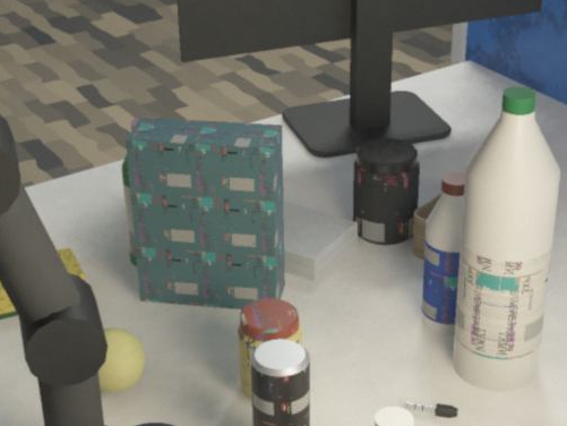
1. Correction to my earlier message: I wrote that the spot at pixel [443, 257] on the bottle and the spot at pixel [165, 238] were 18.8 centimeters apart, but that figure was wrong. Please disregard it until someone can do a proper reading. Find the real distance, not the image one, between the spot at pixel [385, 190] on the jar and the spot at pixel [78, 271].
37.9 centimeters
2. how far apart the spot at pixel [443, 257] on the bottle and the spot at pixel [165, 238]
30.8 centimeters
